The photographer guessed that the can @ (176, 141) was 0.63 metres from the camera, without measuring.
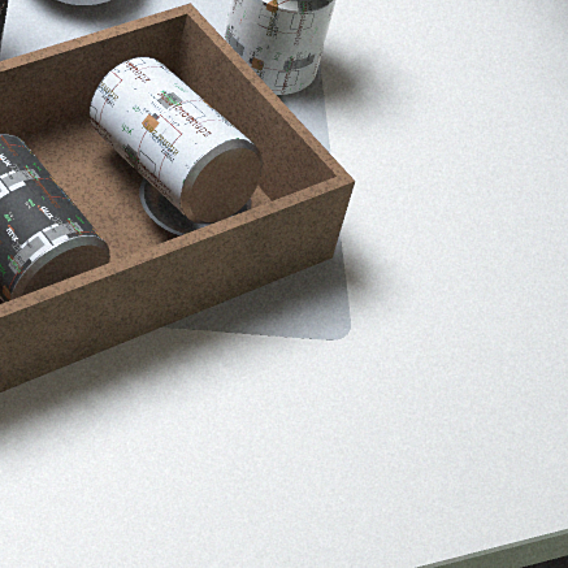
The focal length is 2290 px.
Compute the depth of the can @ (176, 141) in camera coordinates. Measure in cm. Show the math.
Physical size ≈ 6.4 cm
Endpoints: (143, 175), (208, 104)
Apparent size = √((208 − 143)² + (175 − 104)²) = 96 px
Depth = focal length × physical size / apparent size = 2290 × 6.4 / 96 = 152.7 cm
